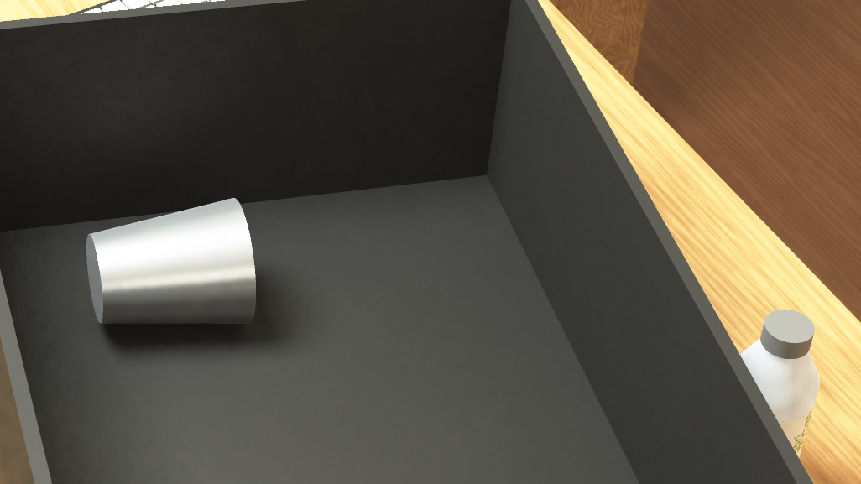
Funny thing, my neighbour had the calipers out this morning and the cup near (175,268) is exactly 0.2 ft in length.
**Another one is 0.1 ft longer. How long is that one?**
0.3 ft

